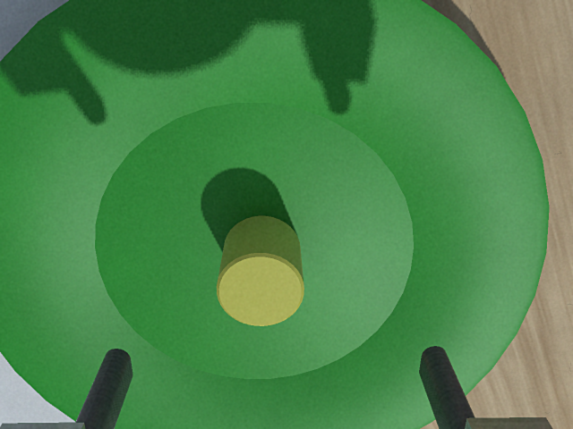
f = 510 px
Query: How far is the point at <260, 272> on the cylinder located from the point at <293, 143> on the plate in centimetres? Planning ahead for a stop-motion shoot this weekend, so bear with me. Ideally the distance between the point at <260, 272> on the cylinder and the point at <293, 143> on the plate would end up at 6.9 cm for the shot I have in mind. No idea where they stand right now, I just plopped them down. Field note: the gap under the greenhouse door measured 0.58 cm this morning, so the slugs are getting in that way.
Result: Roughly 5 cm
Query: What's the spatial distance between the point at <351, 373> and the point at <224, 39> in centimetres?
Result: Roughly 15.8 cm
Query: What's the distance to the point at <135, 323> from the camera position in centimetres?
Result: Roughly 22.9 cm
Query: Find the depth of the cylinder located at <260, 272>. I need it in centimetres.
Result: Roughly 18.1 cm
